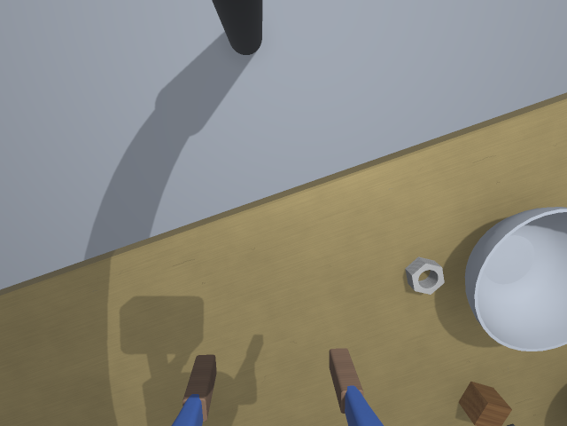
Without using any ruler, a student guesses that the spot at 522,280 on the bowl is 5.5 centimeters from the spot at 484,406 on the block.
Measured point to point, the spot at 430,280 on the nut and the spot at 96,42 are 98.3 centimeters apart.
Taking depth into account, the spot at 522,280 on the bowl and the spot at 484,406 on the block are 14.9 centimeters apart.
